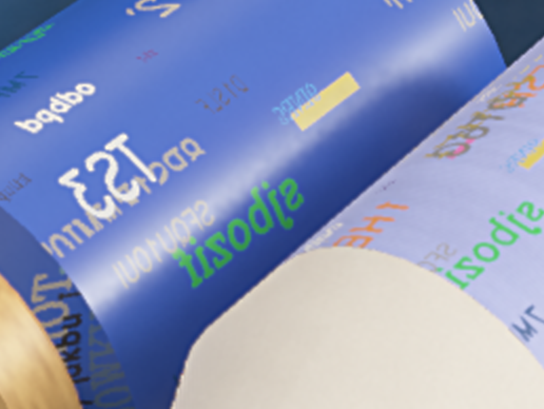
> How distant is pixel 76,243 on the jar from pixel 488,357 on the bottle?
Around 6.9 cm
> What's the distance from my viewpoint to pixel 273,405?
Around 38.4 cm
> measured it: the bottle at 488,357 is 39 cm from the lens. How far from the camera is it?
39 cm
